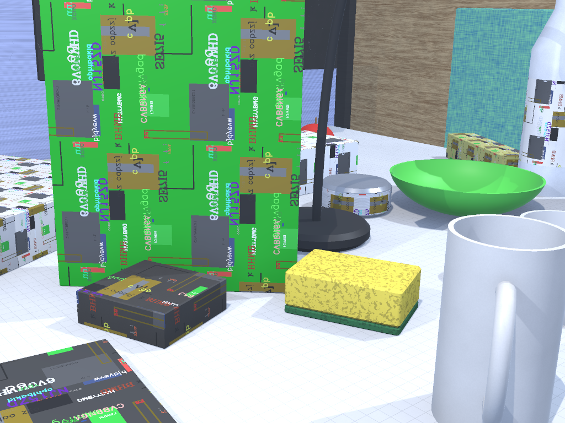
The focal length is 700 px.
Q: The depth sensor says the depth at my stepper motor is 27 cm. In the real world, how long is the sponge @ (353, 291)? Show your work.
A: Depth ~ 54.0 cm
Opposite edges: (285, 280), (418, 302)
Apparent size = sqrt((418 - 285)**2 + (302 - 280)**2) = 135 px
Actual size = depth * apparent size / focal length = 54.0 * 135 / 700 = 10.4 cm
